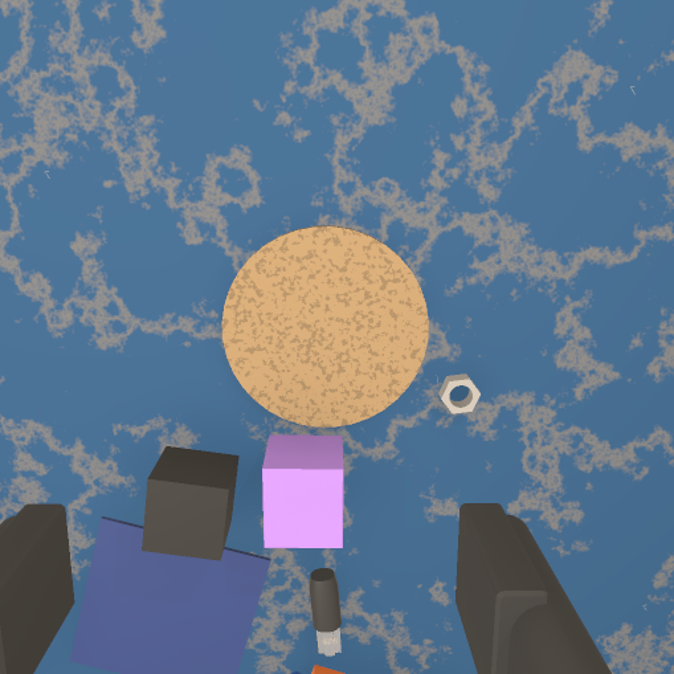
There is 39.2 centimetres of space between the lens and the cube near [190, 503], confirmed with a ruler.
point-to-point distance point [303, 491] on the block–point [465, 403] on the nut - 11.3 centimetres
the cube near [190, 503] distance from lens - 39.2 centimetres
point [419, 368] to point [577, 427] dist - 10.8 centimetres
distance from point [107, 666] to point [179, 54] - 39.8 centimetres
